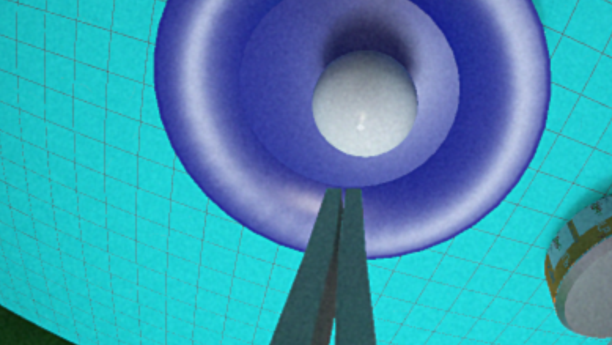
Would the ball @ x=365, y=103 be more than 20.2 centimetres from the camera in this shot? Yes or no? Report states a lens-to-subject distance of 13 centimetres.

no

